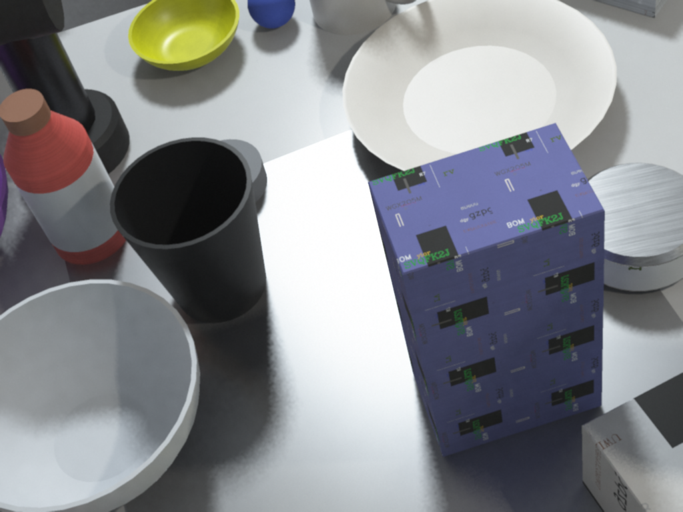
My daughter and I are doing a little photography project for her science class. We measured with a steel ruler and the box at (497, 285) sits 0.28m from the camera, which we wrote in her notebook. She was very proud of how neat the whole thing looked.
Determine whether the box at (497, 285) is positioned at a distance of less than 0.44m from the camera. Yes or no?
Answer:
Yes.
